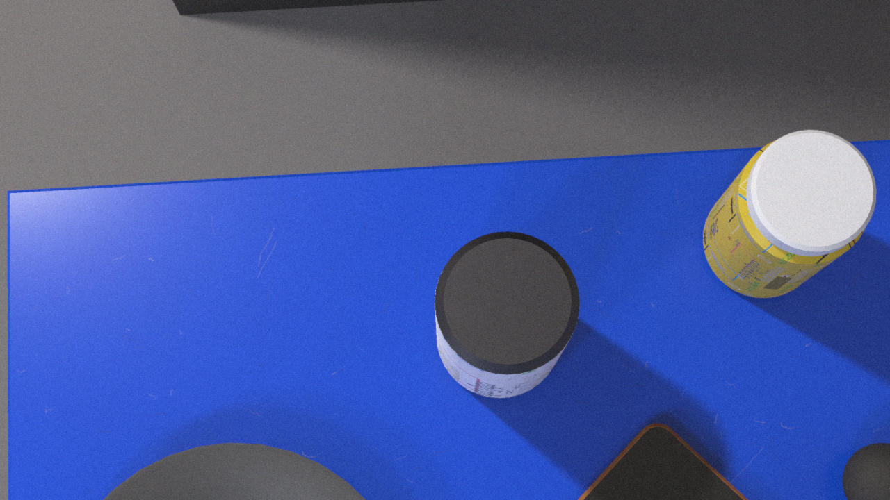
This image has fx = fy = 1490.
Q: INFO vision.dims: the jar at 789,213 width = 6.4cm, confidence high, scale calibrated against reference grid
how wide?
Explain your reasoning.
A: Real span = 6.4 cm (as stated)
There's nothing to calculate: the width is 6.4 cm.
